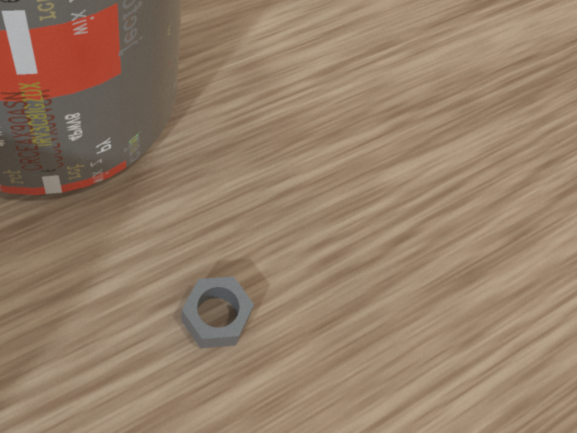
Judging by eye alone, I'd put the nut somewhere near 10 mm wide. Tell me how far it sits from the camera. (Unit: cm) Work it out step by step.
Real size ≈ 1.6 cm
Endpoints: (188, 298), (245, 325)
Size in pixels = √((245 − 188)² + (325 − 298)²) = 63 px
Focal length ≈ 790 px
Depth = focal length × real size / size in pixels = 790 × 1.6 / 63 = 20.1 cm
